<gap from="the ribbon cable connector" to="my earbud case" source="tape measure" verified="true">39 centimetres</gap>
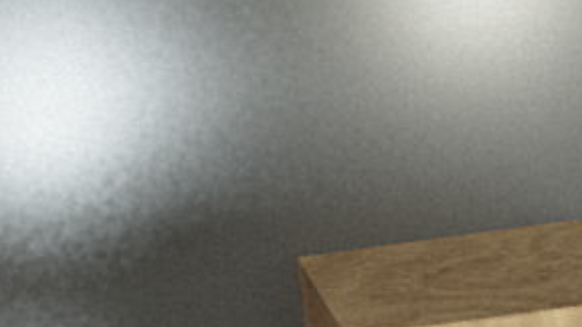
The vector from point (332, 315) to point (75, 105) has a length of 6.4 centimetres.
